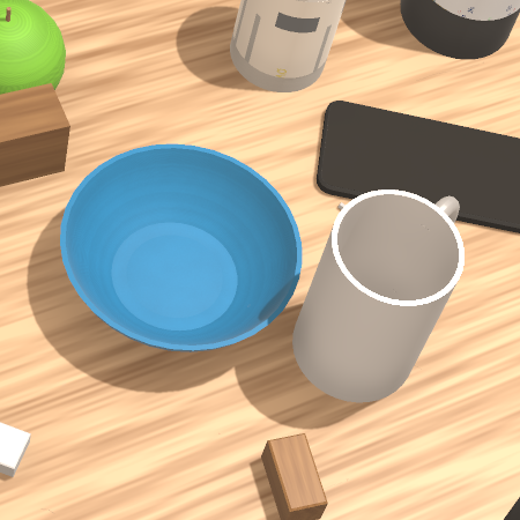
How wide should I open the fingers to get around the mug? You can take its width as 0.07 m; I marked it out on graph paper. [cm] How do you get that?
Actual size: about 7.0 cm, as given
No estimate is needed, so the answer is 7.0 cm.
